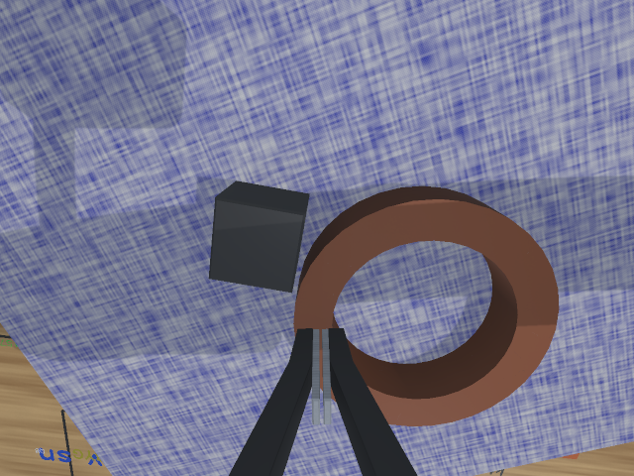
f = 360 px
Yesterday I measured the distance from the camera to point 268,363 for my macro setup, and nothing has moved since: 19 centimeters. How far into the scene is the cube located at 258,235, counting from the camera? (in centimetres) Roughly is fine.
13
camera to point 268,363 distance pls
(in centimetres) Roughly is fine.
19
